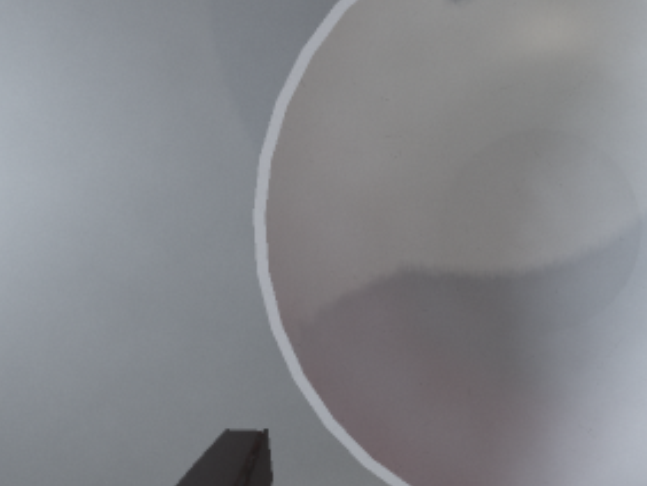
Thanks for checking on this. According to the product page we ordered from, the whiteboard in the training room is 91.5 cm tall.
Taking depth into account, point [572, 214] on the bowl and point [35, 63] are 18.6 cm apart.
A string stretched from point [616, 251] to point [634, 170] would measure 2.8 cm.
